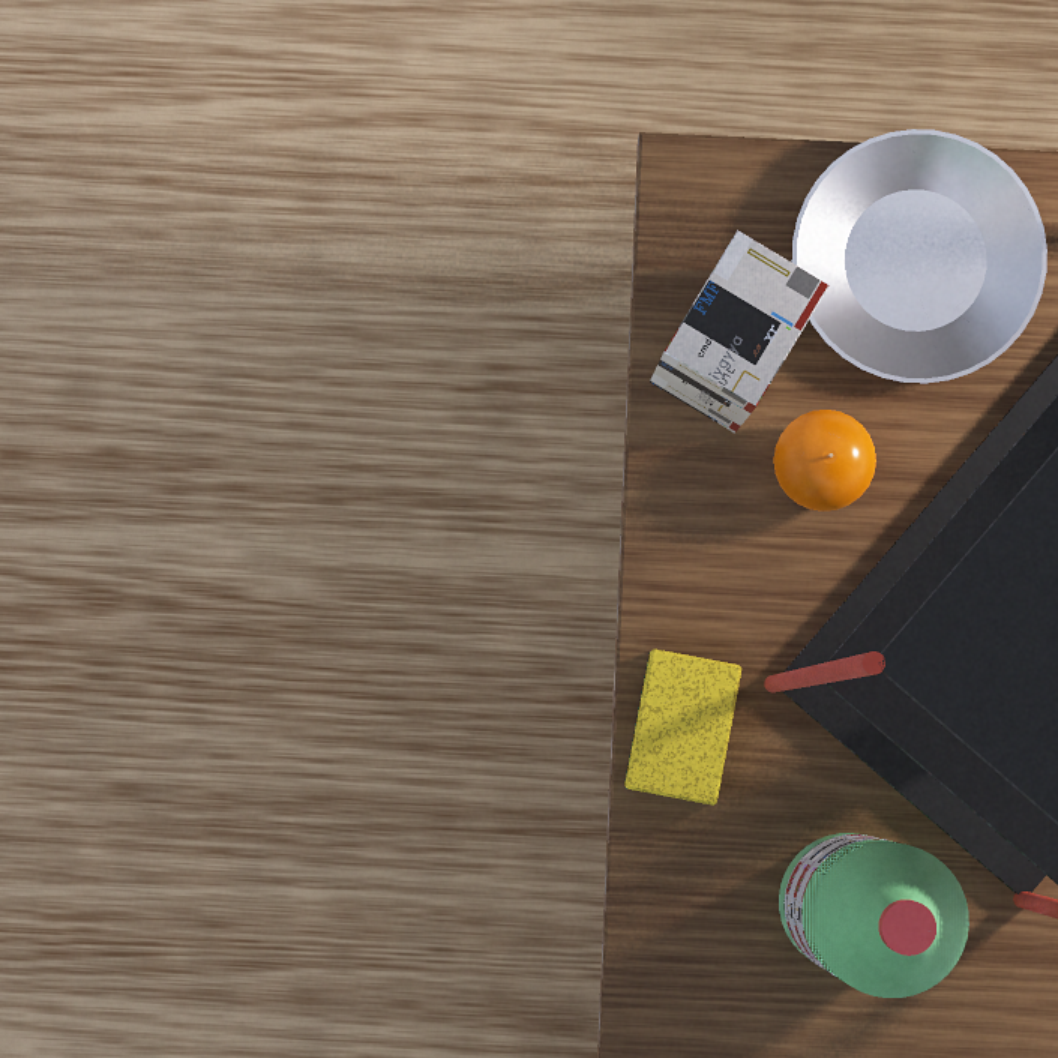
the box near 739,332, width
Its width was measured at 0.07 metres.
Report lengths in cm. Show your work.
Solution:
Physical size = 7.0 cm (given)
So the width is 7.0 cm.
